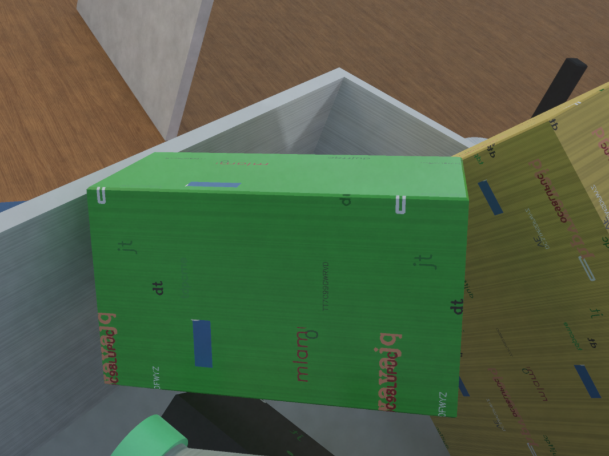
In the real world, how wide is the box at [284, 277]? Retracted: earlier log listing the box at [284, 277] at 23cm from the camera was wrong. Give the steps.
Depth ≈ 25.1 cm
Endpoints: (94, 267), (464, 287)
Span in the image = sqrt((464 - 94)^2 + (287 - 267)^2) = 371 px
Focal length ≈ 750 px
Actual span = depth * span in the image / focal length = 25.1 * 371 / 750 = 12.4 cm
